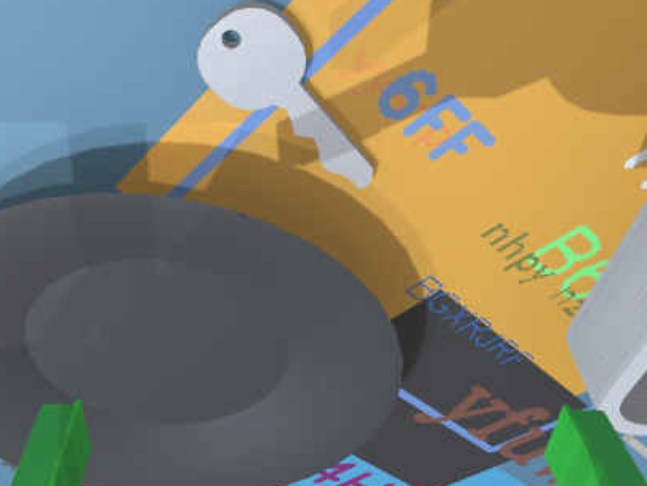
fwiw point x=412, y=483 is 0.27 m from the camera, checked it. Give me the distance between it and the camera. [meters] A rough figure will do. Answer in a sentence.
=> It's 0.27 m.
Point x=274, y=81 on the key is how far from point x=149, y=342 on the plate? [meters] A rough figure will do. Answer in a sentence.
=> It comes to 0.1 m.
